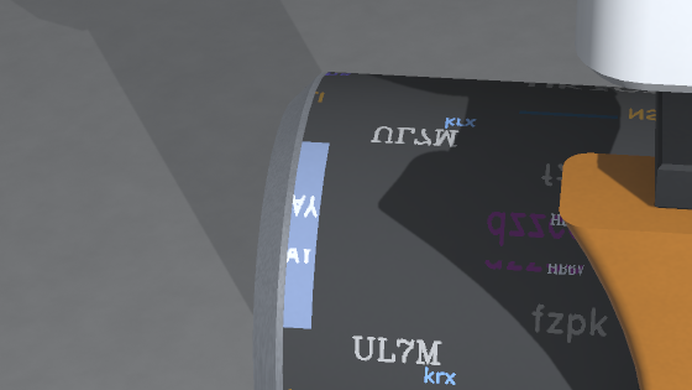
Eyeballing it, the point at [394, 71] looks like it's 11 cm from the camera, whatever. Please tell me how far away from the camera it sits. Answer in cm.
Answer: 273.1
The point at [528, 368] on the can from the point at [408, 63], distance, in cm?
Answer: 252.3
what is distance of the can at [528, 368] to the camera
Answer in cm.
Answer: 23.6
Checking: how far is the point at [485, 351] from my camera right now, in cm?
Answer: 23.6
